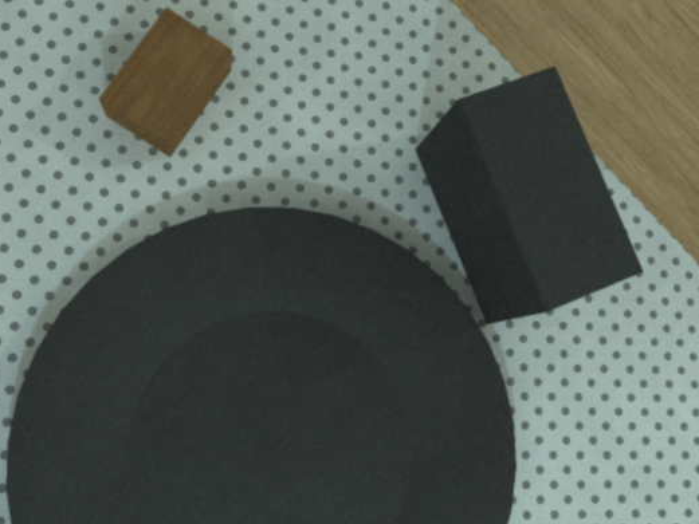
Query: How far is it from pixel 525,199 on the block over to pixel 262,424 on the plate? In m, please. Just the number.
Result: 0.181
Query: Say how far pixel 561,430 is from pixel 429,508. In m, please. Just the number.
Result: 0.092
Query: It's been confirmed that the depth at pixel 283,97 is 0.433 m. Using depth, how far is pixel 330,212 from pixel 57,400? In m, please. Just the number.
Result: 0.179
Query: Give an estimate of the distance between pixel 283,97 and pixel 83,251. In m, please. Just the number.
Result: 0.143
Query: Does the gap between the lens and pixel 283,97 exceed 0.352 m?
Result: yes
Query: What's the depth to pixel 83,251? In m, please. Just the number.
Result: 0.4
